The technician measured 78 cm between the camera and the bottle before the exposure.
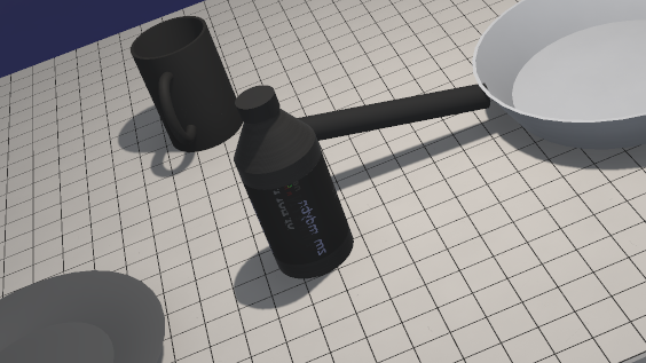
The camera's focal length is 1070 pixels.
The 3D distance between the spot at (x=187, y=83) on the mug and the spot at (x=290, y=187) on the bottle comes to 24.3 cm.
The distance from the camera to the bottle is 78 cm.
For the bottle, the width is 6.1 cm.
